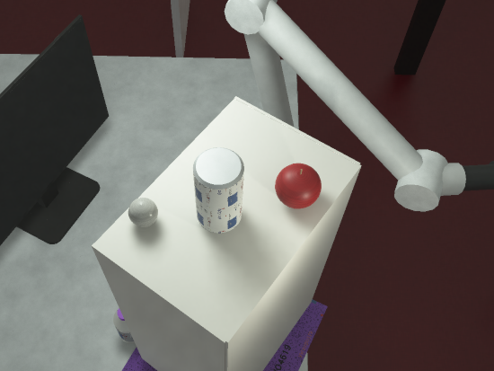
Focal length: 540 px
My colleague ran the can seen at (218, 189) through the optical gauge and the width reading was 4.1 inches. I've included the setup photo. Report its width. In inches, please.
4.1
